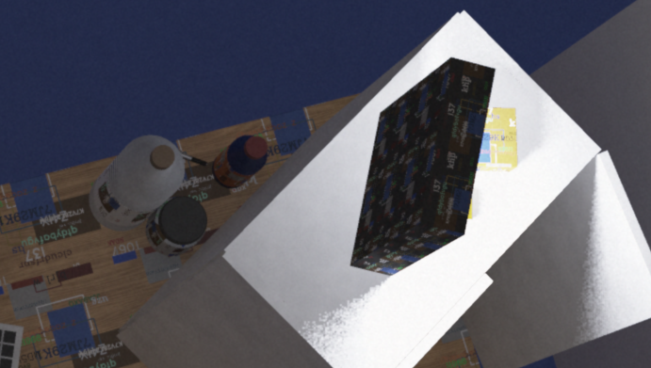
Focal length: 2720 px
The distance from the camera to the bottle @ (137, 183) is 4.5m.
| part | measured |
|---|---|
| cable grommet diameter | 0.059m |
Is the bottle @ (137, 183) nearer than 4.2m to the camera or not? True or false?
false
